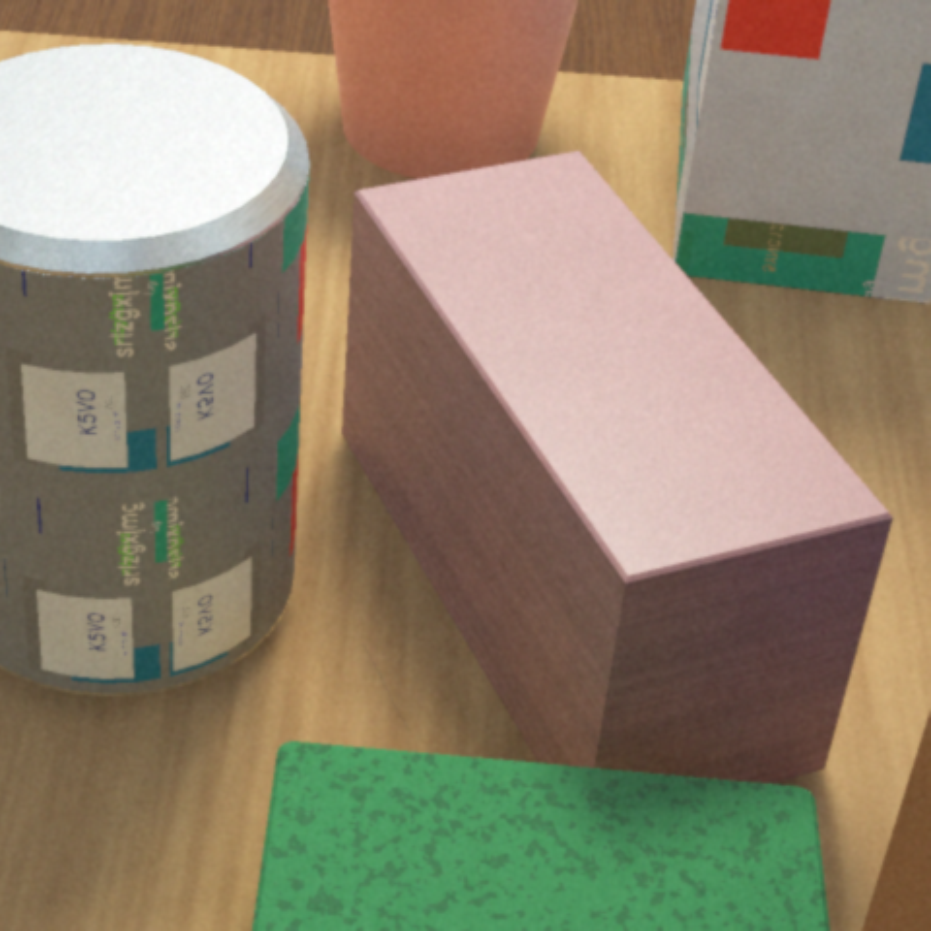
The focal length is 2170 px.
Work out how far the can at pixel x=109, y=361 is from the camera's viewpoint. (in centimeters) 37.7
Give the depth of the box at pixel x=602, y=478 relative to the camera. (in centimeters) 38.8
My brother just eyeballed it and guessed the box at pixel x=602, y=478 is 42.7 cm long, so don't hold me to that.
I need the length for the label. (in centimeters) 14.4
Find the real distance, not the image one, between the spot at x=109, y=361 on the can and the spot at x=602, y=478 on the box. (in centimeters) 9
